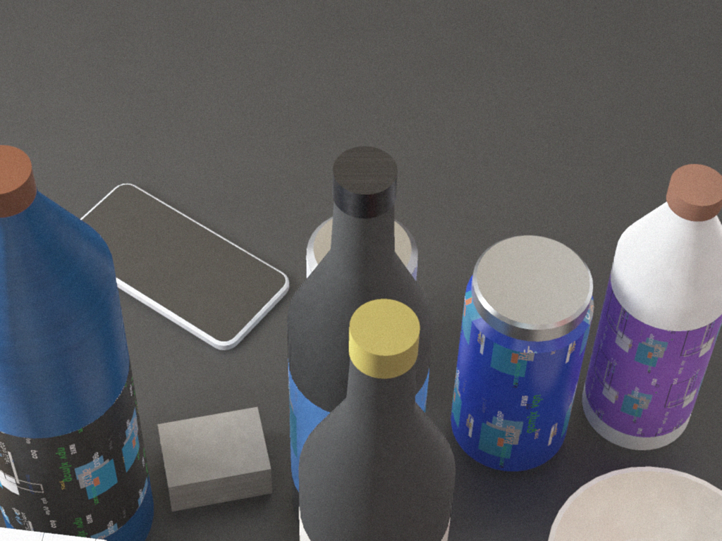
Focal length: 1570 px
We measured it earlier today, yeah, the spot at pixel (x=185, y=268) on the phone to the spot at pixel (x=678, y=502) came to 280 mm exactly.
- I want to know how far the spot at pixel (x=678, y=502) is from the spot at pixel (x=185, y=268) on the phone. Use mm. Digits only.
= 280
